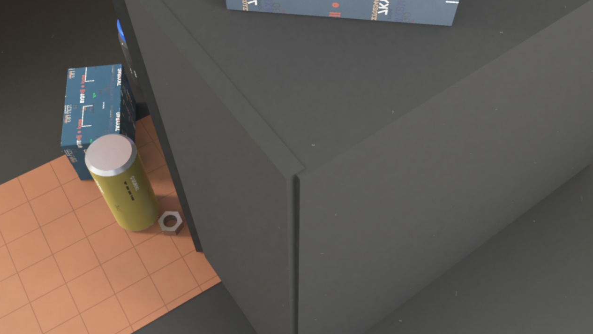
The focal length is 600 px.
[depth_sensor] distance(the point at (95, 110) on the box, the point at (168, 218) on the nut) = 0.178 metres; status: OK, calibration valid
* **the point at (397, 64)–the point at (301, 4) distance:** 0.072 metres.
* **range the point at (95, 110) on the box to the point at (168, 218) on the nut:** 0.178 metres.
